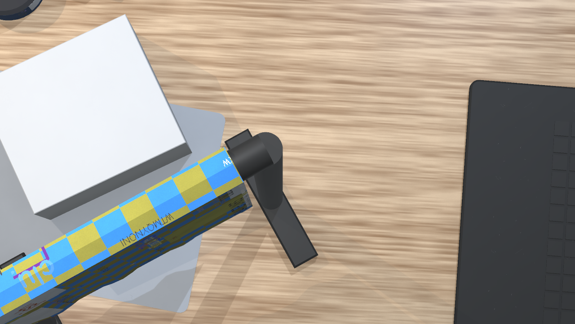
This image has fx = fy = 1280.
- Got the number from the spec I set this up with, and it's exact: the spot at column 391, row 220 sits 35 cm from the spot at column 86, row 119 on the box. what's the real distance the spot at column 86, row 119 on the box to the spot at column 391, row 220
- 35 cm
